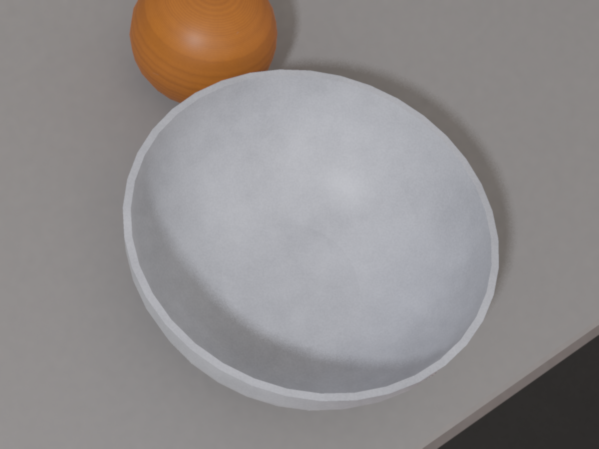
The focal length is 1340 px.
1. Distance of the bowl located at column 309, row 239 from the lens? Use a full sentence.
The bowl located at column 309, row 239 sits 23 inches from the camera.
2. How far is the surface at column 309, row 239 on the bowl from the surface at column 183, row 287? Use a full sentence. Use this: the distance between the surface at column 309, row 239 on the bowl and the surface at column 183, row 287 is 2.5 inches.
Measured in 3D, the distance from the surface at column 309, row 239 on the bowl to the surface at column 183, row 287 is 2.5 inches.
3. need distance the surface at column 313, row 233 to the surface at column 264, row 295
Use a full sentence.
The direct distance between the surface at column 313, row 233 and the surface at column 264, row 295 works out to 1.5 inches.
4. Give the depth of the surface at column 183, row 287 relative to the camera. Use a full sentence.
Relative to the camera, the surface at column 183, row 287 sits at a depth of 21.8 inches.
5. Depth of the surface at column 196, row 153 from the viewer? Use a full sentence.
The depth of the surface at column 196, row 153 is 22.3 inches.
